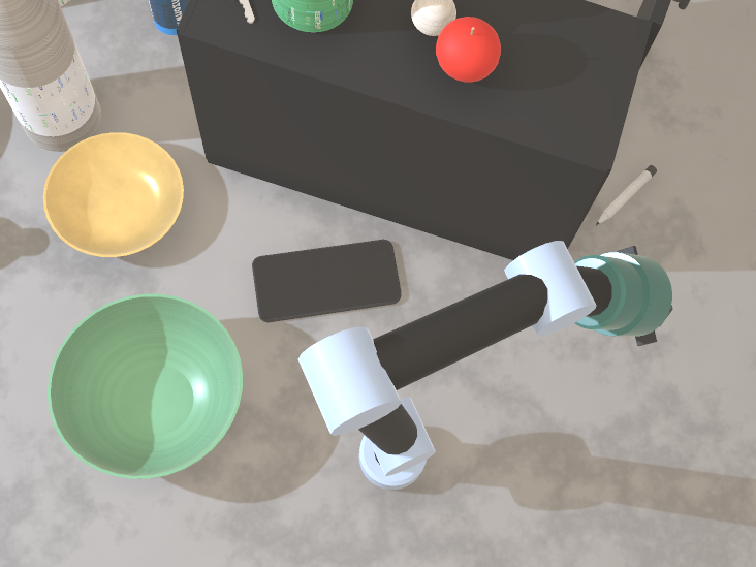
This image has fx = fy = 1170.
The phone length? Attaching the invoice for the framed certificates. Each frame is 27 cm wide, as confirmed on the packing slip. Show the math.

Depth ≈ 131.8 cm
Endpoints: (256, 290), (397, 269)
Size in pixels = √((397 − 256)² + (290 − 269)²) = 143 px
Physical size = depth × size in pixels ÷ focal length = 131.8 × 143 ÷ 1170 = 16.1 cm
